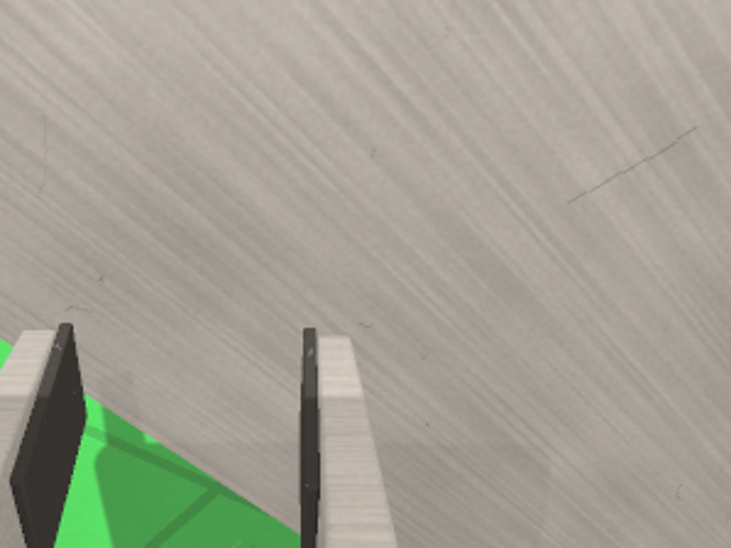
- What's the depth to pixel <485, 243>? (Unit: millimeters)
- around 117 millimeters
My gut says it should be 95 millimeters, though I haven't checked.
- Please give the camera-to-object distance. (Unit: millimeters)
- around 117 millimeters
